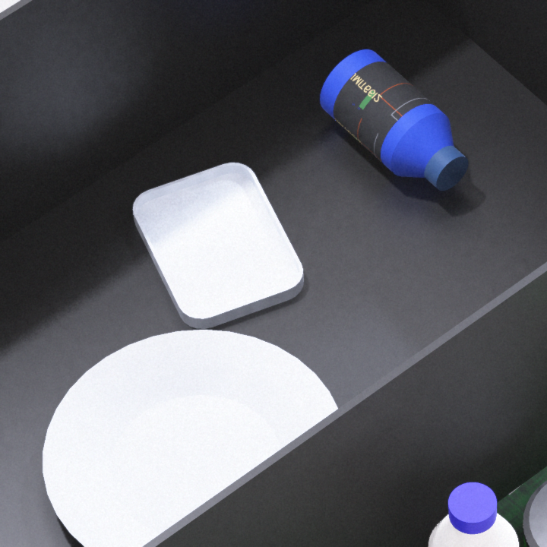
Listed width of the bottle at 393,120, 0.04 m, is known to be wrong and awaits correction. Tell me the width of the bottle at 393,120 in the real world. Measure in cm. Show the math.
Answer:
Distance ≈ 266.4 cm
Endpoints: (371, 152), (423, 95)
Span in pixels = √((423 − 371)² + (152 − 95)²) = 77 px
Focal length ≈ 3770 px
Actual span = distance × span in pixels / focal length = 266.4 × 77 / 3770 = 5.4 cm
